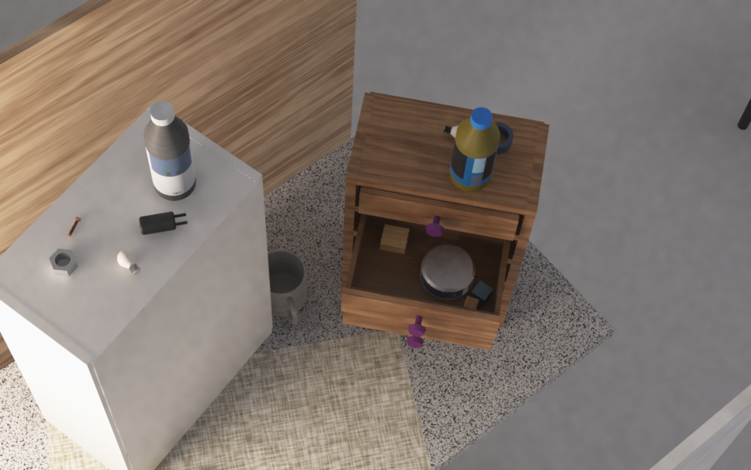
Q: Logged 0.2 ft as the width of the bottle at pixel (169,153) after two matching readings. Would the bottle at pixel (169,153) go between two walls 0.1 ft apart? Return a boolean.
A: False
